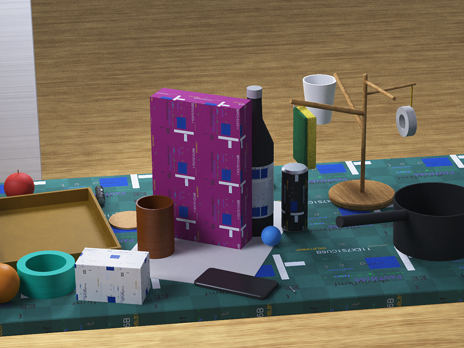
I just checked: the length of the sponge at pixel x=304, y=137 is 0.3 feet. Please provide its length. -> 0.3 feet
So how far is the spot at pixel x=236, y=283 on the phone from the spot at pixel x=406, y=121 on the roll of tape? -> Roughly 1.5 feet
